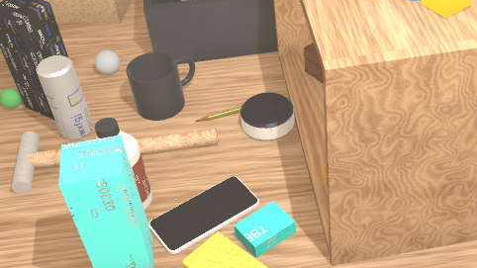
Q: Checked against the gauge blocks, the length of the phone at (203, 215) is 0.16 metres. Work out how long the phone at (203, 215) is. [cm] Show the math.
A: Actual span ~ 16.0 cm, as given
Answer: 16.0 cm
